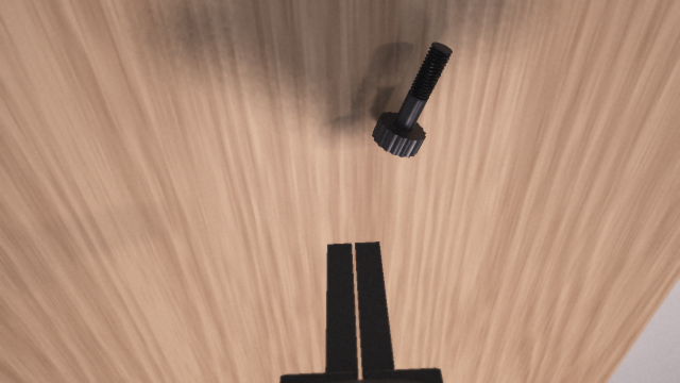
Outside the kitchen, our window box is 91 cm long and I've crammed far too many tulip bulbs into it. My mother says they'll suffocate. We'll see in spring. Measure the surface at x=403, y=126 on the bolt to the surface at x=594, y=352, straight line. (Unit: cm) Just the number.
24.2
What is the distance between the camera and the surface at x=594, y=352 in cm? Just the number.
30.7
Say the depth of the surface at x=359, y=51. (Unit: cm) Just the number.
16.3
